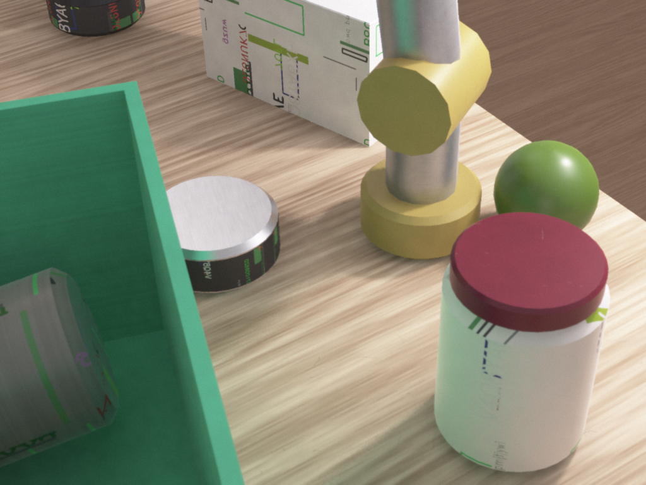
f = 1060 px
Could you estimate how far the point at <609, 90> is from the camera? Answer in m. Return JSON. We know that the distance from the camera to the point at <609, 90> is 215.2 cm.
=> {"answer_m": 2.152}
